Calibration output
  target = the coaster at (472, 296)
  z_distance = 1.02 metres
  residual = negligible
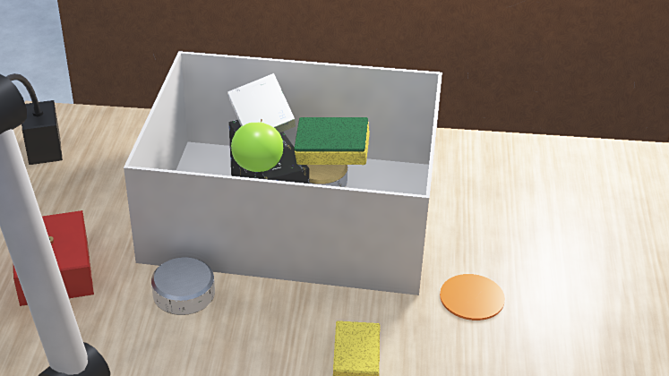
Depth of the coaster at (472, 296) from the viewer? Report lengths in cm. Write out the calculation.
Depth ≈ 102.0 cm (as stated)
No estimate is needed, so the answer is 102.0 cm.
